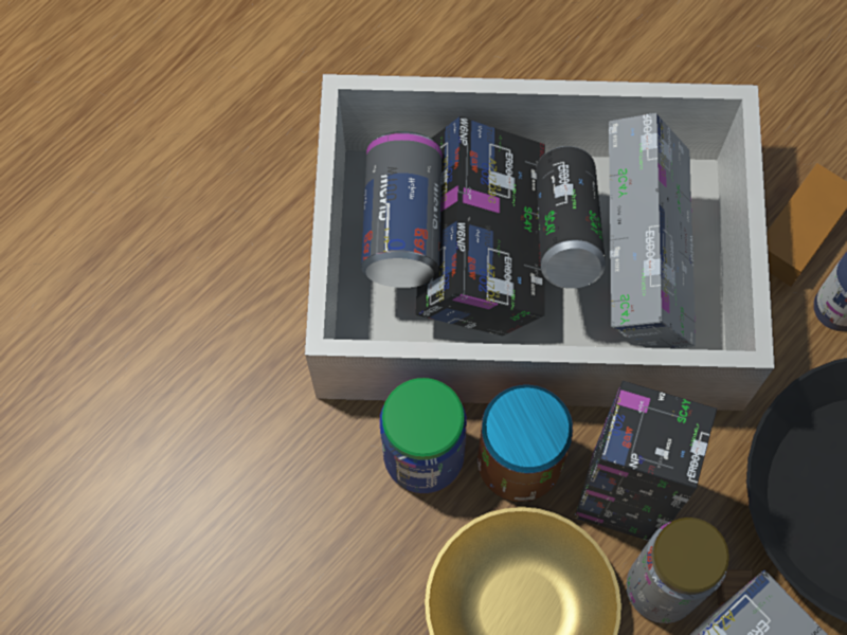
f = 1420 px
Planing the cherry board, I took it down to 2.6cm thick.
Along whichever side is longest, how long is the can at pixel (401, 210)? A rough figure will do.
Maybe 13cm.
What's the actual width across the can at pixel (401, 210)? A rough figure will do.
6cm wide.
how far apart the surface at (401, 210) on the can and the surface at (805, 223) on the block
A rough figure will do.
roughly 38cm
